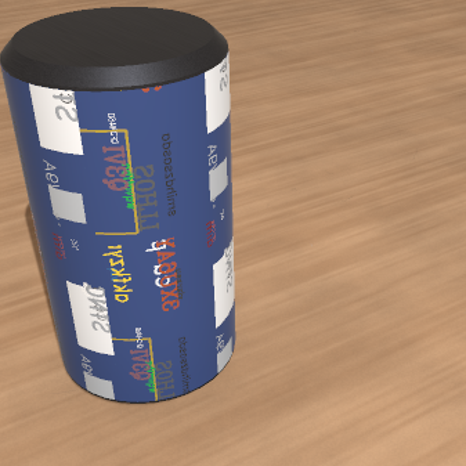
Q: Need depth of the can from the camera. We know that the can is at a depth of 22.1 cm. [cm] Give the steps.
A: Distance = 22.1 cm (from the question)
There's nothing to calculate: the depth is 22.1 cm.
